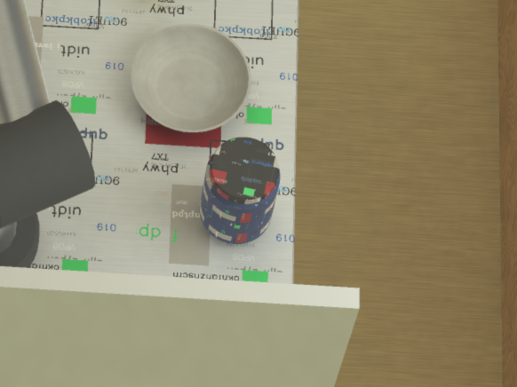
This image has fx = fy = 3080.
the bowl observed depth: 3.51 meters
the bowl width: 0.14 meters
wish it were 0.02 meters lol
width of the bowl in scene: 0.14 meters
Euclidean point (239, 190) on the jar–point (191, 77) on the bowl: 0.23 meters
